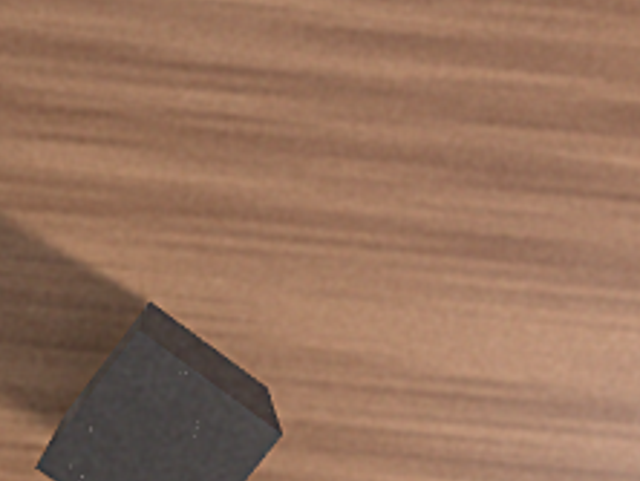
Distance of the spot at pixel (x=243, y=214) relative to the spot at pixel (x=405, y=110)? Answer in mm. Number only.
42
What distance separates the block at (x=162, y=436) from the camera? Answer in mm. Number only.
147
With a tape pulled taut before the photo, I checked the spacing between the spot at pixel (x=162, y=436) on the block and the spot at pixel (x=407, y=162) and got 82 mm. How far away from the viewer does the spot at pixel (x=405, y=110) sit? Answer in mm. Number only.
184
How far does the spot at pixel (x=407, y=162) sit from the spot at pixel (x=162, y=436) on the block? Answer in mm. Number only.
82
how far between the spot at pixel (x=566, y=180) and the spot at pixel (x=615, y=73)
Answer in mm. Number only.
24
